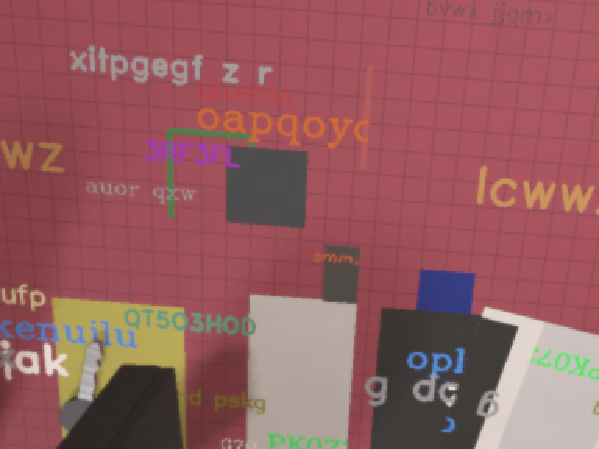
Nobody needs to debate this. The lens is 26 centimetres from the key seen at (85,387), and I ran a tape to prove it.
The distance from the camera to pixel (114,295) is 24.5 centimetres.
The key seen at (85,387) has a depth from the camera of 26 centimetres.
